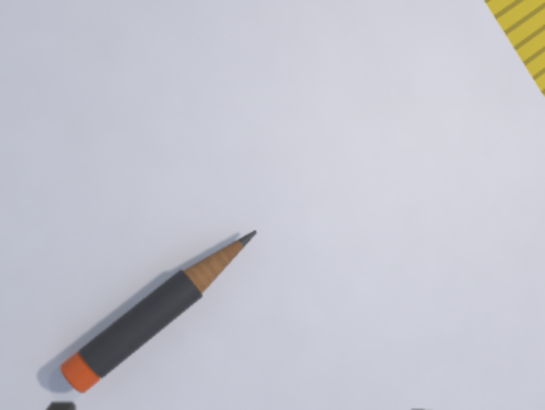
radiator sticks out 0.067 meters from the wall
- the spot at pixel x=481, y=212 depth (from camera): 0.283 meters
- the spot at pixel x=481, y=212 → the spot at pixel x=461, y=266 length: 0.03 meters
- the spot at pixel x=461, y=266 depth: 0.279 meters
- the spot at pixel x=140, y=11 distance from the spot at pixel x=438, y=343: 0.209 meters
